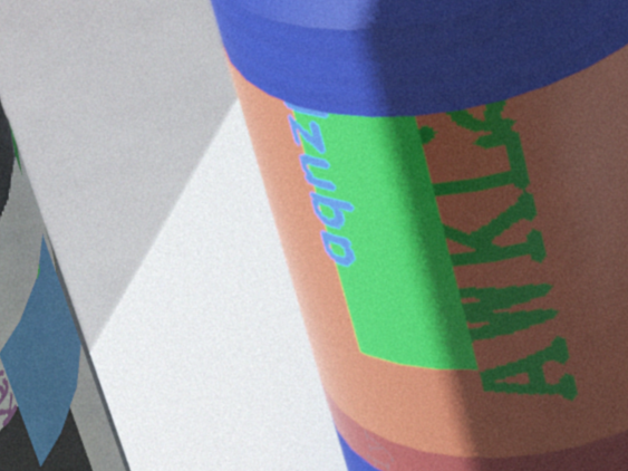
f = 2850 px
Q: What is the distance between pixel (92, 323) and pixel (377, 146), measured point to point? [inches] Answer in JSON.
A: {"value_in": 52.1}
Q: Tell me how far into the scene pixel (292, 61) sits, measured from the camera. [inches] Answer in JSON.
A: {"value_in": 14.9}
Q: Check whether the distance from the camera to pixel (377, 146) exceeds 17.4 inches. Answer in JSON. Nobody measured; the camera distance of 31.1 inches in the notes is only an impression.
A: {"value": false}
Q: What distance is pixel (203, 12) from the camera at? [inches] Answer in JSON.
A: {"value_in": 77.2}
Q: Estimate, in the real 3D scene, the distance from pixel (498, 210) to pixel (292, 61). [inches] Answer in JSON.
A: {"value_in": 1.3}
